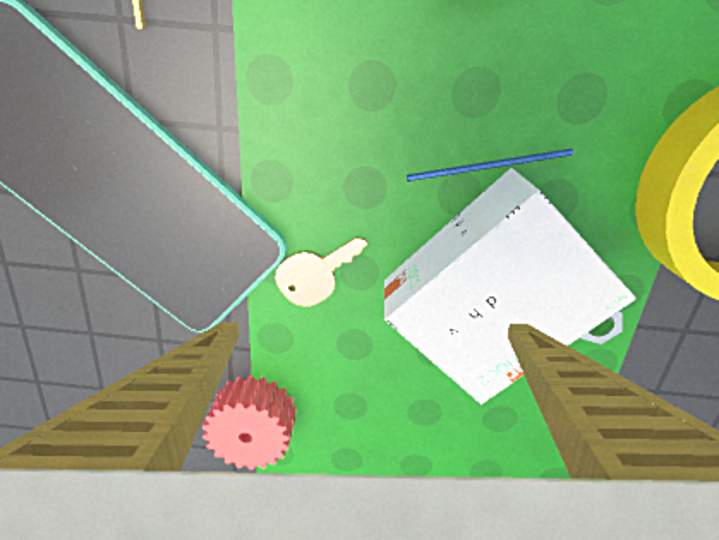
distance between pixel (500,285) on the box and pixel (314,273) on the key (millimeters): 90
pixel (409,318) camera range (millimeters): 189
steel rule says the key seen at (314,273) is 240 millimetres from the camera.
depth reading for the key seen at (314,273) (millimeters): 240
